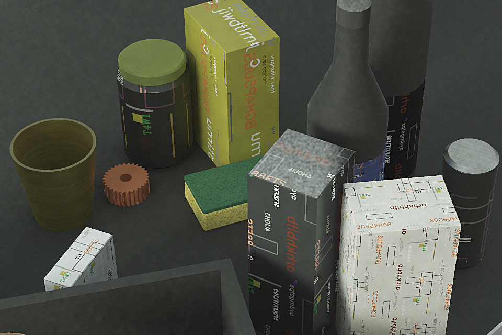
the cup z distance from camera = 45.2 inches
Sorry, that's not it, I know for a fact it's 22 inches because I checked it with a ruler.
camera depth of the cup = 22 inches
